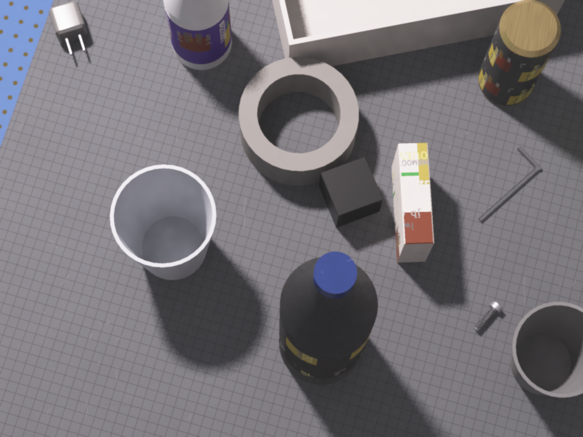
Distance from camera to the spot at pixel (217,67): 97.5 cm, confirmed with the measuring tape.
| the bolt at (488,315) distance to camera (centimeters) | 92.6 |
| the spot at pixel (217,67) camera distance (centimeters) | 97.5 |
